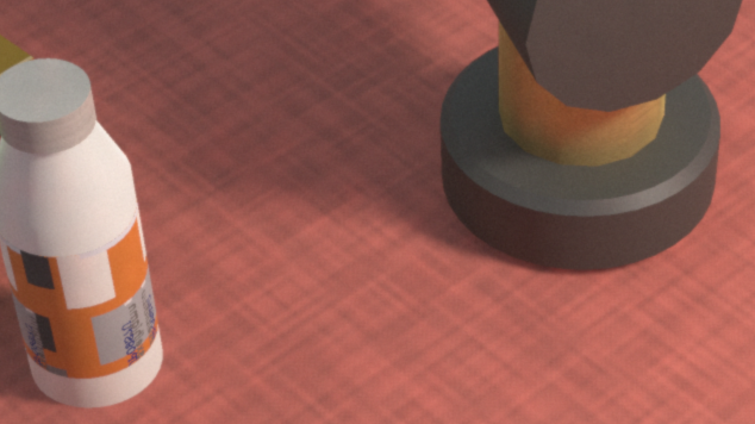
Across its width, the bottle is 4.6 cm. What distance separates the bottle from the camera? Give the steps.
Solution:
Physical size ≈ 4.6 cm (given)
Endpoints: (0, 245), (139, 220)
Apparent size = sqrt((139 - 0)^2 + (245 - 220)^2) = 141 px
Focal length ≈ 2140 px
Distance = focal length * physical size / apparent size = 2140 * 4.6 / 141 = 69.8 cm
